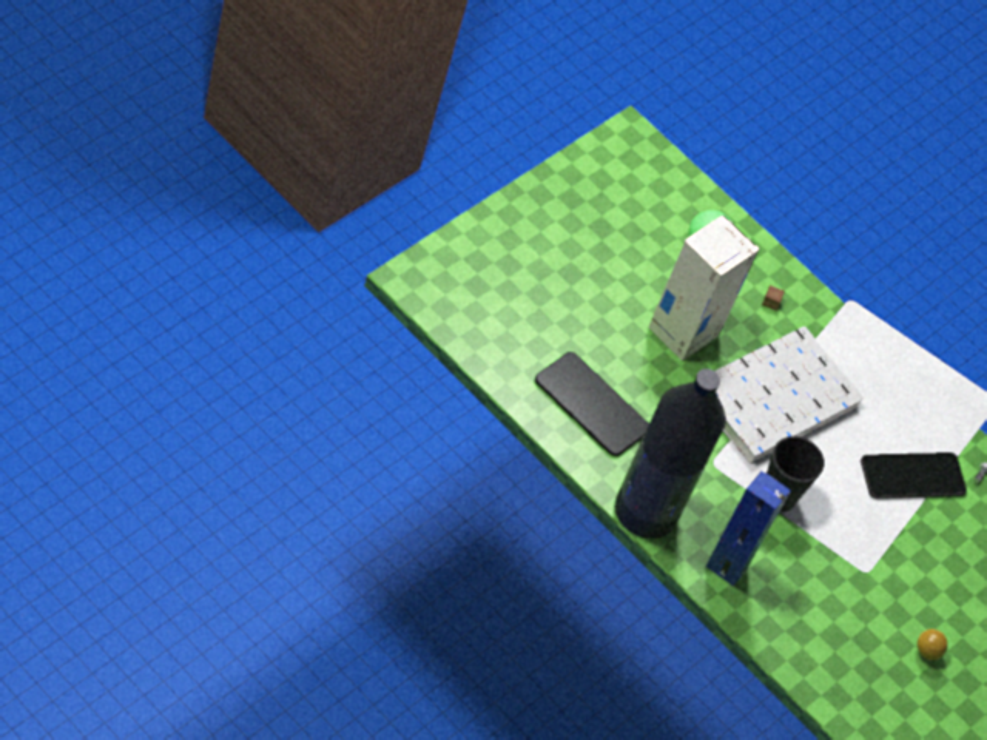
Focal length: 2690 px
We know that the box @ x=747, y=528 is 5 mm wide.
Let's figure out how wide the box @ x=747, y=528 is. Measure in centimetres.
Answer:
It looks closer to 5 centimetres, so I'd double-check that 5 mm.
